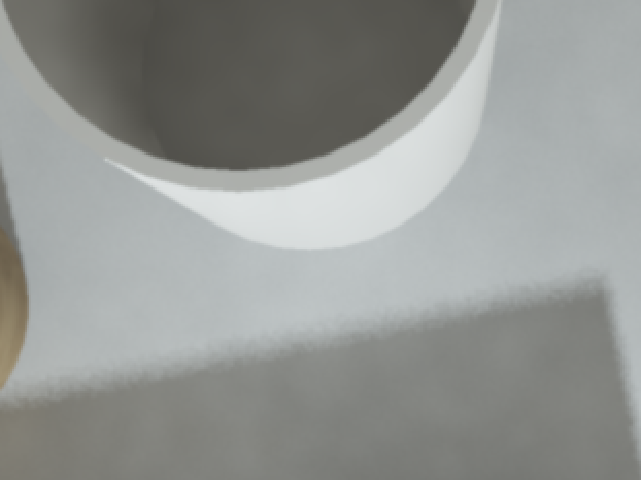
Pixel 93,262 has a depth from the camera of 0.317 m.
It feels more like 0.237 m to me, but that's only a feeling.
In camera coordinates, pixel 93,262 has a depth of 0.317 m.
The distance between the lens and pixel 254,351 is 0.312 m.
